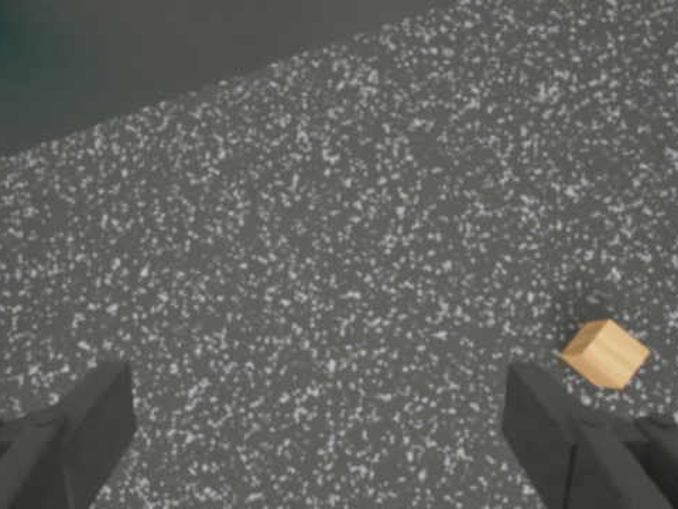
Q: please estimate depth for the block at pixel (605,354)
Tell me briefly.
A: The camera is separated from the block at pixel (605,354) by 315 mm.
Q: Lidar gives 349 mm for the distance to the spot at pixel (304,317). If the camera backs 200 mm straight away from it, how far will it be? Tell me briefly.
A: Going by the figure you gave, it's 549 mm.
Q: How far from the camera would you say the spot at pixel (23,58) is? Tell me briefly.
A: Seen from the camera, the spot at pixel (23,58) lies at a depth of 1401 mm.
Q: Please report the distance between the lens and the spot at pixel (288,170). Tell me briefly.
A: Along the camera's viewing axis, the spot at pixel (288,170) is 373 mm out.
